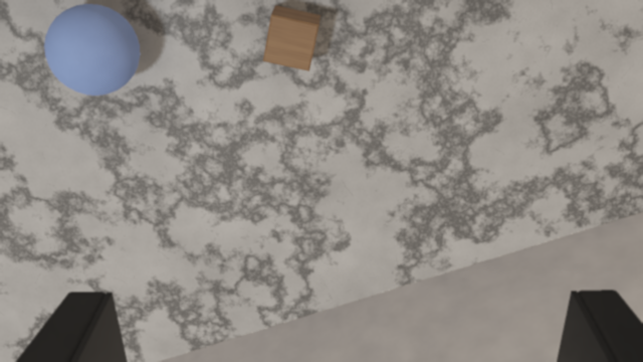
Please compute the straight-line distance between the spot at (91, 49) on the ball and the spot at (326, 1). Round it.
6 inches

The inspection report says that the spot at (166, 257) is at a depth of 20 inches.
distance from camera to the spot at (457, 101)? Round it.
17 inches

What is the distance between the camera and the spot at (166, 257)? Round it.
20 inches

